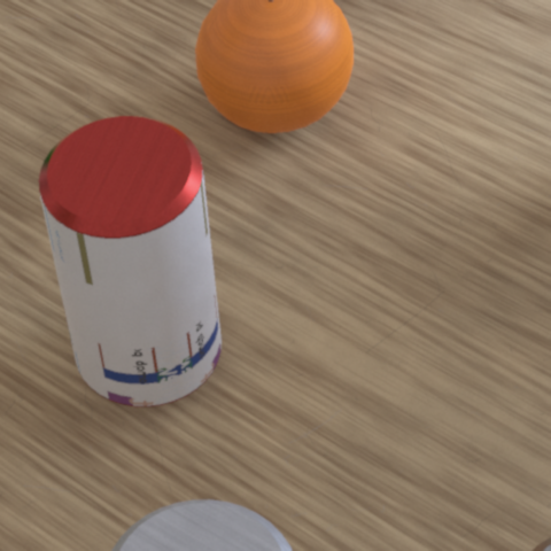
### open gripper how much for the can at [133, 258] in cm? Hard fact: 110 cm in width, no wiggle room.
Roughly 6.4 cm. The 110 cm figure must have the wrong number or unit.

